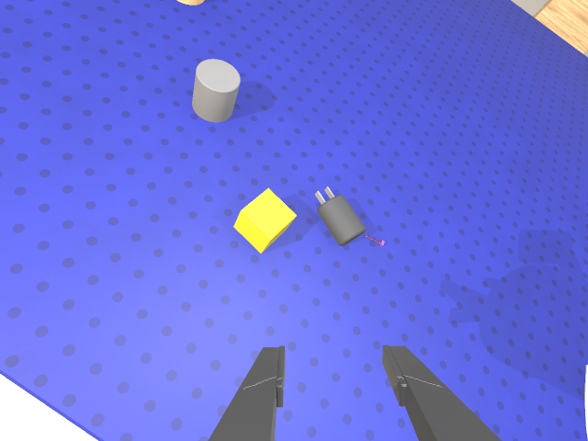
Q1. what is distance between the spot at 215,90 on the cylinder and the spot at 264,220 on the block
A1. 5.2 inches

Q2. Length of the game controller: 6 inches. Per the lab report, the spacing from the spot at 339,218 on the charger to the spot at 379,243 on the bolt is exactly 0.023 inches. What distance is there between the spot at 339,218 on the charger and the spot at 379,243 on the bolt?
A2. That 0.023 inches doesn't fit this picture. I'd estimate 2.3 inches.

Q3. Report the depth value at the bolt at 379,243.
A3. 14.2 inches

